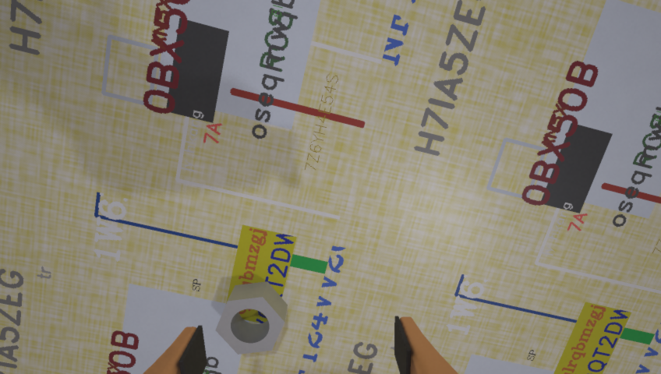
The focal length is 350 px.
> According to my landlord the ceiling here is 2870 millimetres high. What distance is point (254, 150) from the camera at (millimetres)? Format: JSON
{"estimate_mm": 219}
